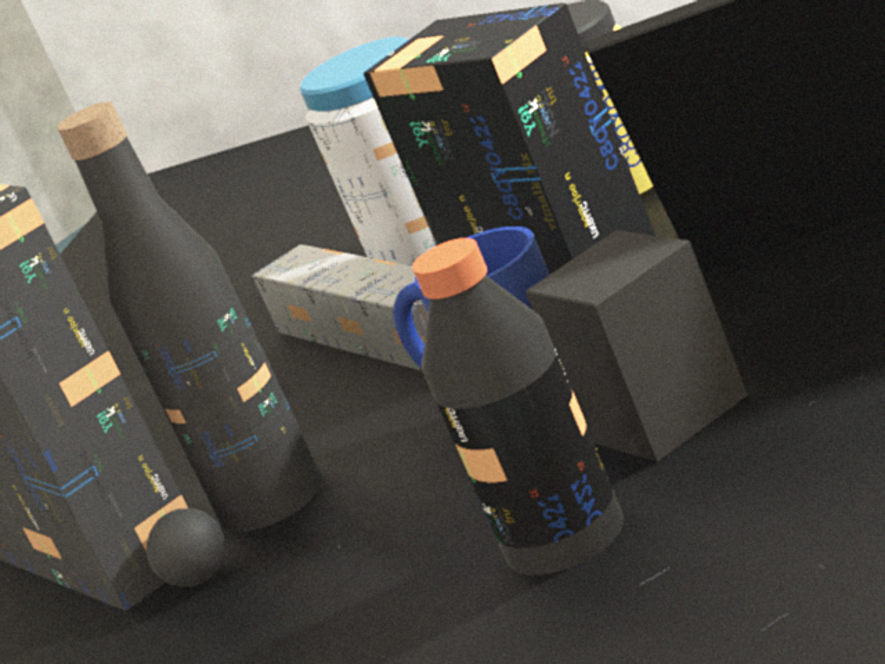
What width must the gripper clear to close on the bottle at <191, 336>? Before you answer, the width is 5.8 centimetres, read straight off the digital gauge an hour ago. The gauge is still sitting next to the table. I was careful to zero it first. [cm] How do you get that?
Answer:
Physical size = 5.8 cm (as stated)
Answer: 5.8 cm
